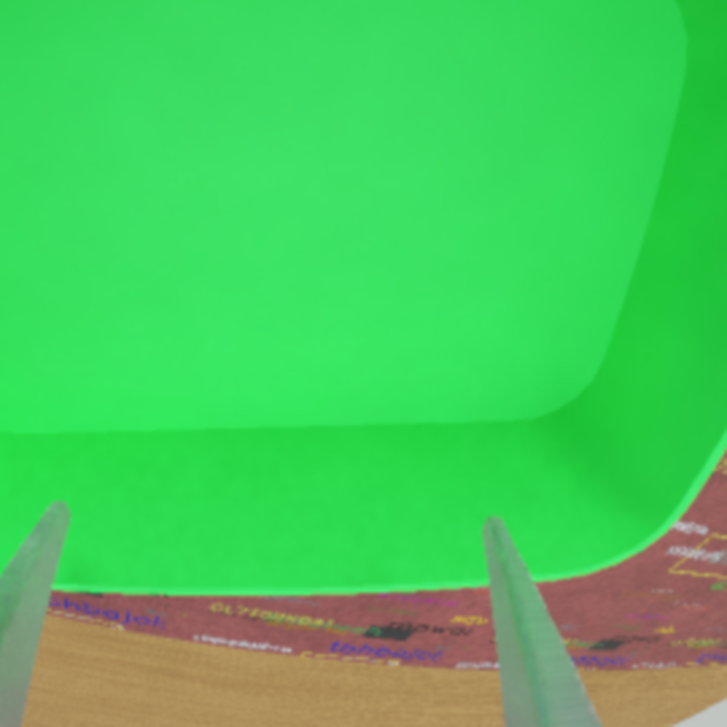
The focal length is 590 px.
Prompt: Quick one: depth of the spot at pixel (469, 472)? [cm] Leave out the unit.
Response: 25

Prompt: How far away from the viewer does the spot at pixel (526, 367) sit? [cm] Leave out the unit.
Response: 25

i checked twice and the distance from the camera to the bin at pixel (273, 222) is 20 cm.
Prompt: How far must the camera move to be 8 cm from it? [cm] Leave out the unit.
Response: 12

